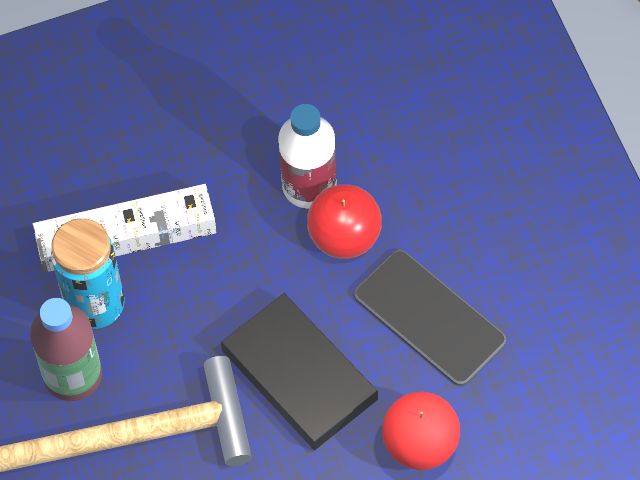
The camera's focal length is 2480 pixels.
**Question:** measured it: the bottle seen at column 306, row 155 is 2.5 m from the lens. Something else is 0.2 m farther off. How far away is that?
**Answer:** 2.7 m

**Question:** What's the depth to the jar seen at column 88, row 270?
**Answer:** 2.42 m

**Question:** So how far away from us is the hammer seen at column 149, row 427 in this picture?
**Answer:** 2.46 m

